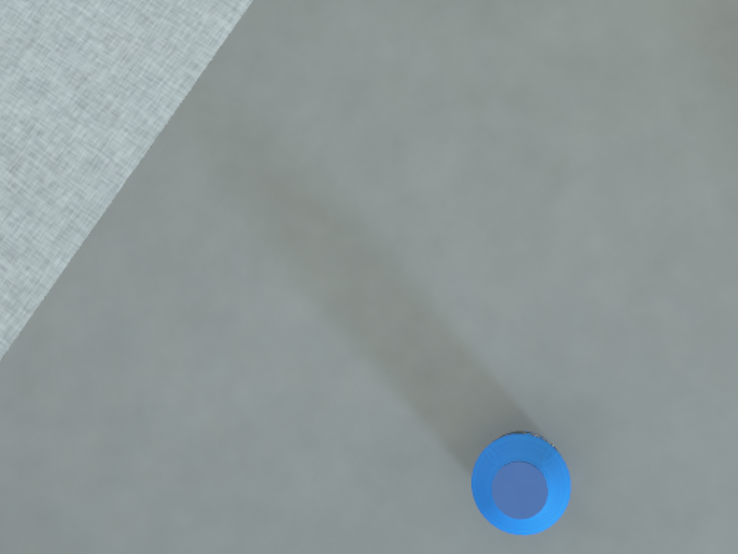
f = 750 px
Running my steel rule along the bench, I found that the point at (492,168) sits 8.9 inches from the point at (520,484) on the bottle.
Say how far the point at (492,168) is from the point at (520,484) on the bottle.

8.9 inches

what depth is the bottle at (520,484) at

14 inches

